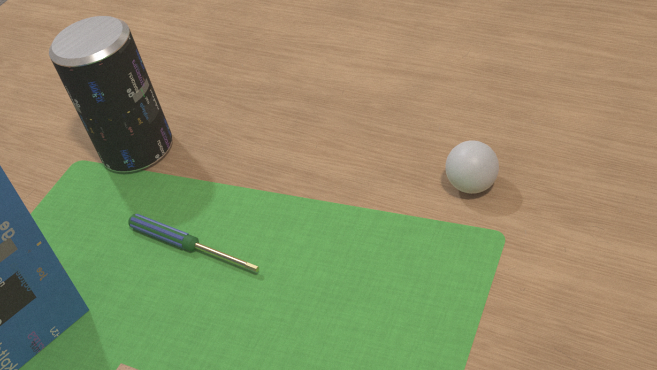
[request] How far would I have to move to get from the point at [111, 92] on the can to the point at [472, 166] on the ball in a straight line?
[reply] 0.289m
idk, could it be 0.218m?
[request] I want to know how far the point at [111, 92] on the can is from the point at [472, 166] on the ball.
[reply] 0.289m
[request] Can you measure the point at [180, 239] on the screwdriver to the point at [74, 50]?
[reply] 0.17m
